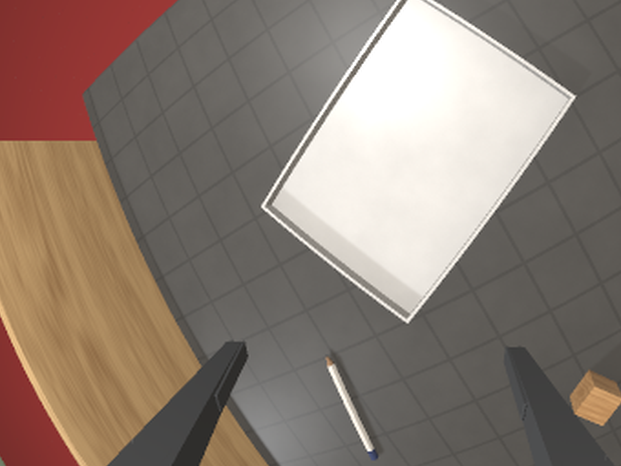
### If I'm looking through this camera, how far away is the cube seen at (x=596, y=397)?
around 35 cm

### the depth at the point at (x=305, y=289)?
around 49 cm

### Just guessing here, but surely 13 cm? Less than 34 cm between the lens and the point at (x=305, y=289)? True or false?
false

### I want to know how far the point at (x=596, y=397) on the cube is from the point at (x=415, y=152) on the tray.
around 29 cm

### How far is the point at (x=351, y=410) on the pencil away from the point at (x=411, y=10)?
around 42 cm

